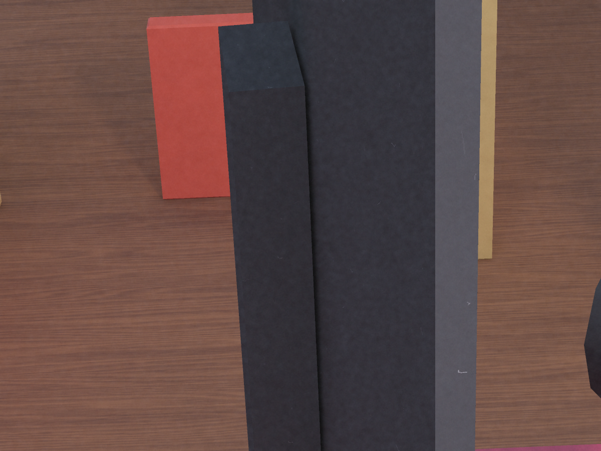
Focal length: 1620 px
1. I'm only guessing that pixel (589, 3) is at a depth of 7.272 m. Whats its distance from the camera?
roughly 3.686 m
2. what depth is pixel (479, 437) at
roughly 2.331 m
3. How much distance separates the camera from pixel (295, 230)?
roughly 0.56 m
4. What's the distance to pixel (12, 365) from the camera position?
roughly 2.537 m
